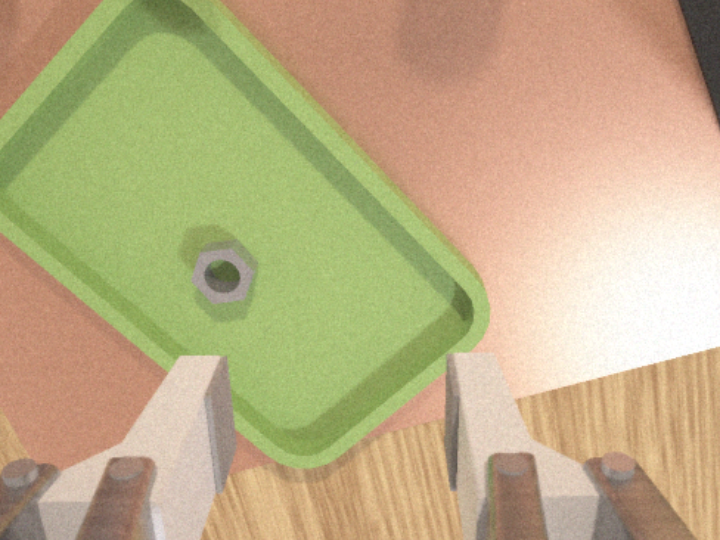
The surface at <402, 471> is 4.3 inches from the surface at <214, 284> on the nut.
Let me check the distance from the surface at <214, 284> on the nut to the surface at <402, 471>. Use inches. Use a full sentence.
The segment joining the surface at <214, 284> on the nut and the surface at <402, 471> has a length of 4.3 inches.
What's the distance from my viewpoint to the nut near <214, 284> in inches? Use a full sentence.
Along the camera's viewing axis, the nut near <214, 284> is 10.3 inches out.
